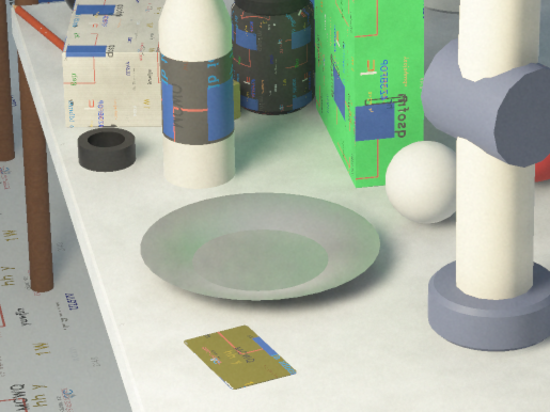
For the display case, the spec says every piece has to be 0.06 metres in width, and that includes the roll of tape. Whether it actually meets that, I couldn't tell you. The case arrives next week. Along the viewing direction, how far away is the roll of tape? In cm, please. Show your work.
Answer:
Physical size: about 4.8 cm
Edge pixels: (78, 149), (135, 149)
Apparent size = 135 - 78 = 57 px
Focal length: about 3190 px
Distance from the camera = focal length * physical size / apparent size = 3190 * 4.8 / 57 = 268.6 cm
